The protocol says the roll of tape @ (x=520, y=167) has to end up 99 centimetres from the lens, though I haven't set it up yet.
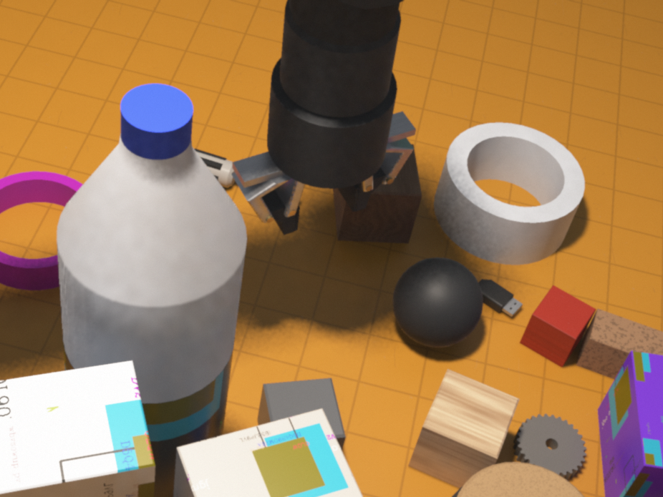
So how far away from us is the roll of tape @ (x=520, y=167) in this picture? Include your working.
True size: about 10.3 cm
Edges: (442, 171), (573, 215)
Size in pixels = sqrt((573 - 442)^2 + (215 - 171)^2) = 138 px
Focal length: about 1140 px
Distance from the camera = focal length * true size / size in pixels = 1140 * 10.3 / 138 = 85.1 cm
